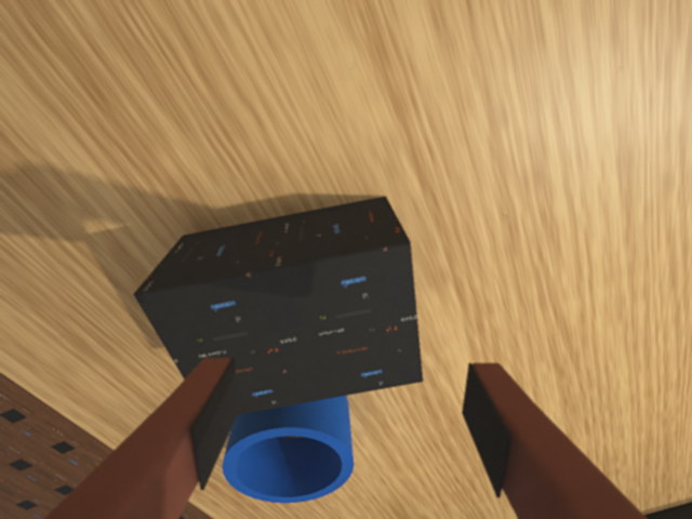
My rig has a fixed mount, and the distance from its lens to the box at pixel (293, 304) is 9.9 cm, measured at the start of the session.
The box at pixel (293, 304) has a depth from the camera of 9.9 cm.
